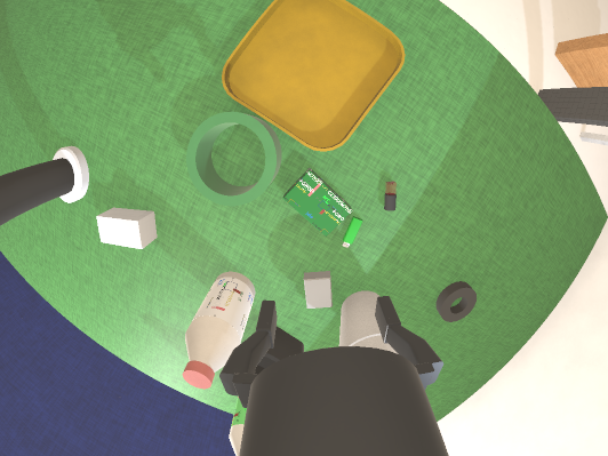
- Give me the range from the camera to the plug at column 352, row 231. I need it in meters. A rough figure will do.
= 0.32
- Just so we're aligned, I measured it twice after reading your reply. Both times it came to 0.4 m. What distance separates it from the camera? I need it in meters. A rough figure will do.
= 0.4
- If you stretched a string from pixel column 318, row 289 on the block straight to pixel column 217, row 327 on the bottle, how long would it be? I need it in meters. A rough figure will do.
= 0.18
